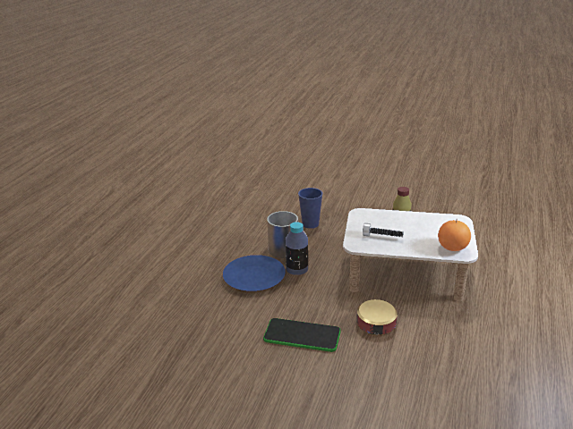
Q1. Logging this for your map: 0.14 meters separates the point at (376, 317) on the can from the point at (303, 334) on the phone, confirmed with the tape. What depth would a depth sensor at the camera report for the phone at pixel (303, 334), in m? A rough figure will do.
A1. 1.13 meters.

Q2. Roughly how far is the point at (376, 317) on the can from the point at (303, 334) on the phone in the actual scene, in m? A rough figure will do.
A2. 0.14 meters.

